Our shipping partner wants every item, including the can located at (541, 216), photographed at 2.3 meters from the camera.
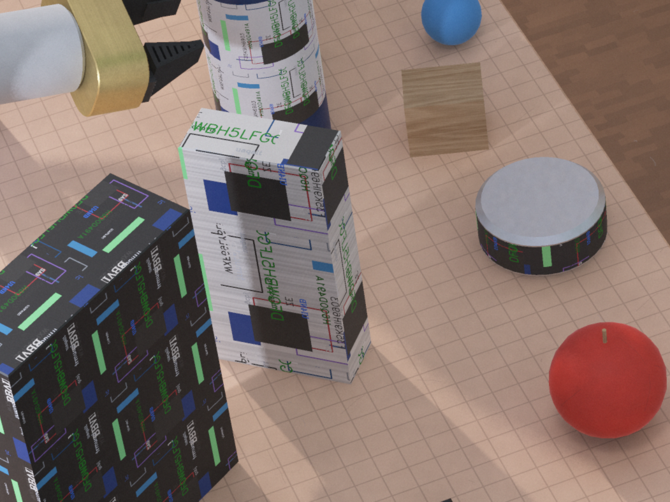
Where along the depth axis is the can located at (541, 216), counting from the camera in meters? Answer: 2.02 meters
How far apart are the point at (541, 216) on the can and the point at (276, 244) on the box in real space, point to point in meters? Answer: 0.2 meters
